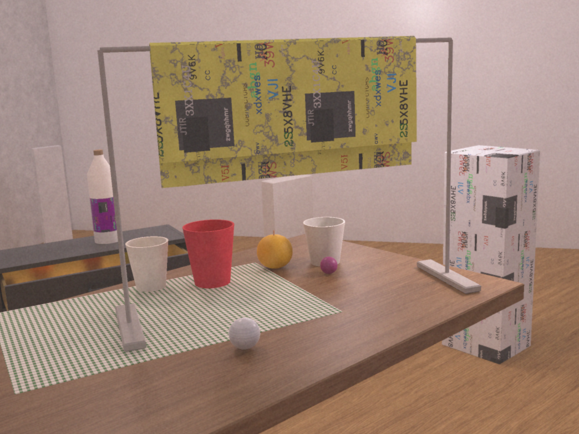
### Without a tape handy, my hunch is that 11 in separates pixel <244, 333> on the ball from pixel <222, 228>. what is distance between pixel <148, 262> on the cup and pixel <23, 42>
The direct distance between pixel <148, 262> on the cup and pixel <23, 42> works out to 158 in.

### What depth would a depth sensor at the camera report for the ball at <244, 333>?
The camera sees the ball at <244, 333> at a depth of 34.4 in.

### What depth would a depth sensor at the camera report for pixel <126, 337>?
Pixel <126, 337> has a depth from the camera of 36.3 in.

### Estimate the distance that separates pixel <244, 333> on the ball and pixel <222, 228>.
The vector from pixel <244, 333> on the ball to pixel <222, 228> has a length of 13.7 in.

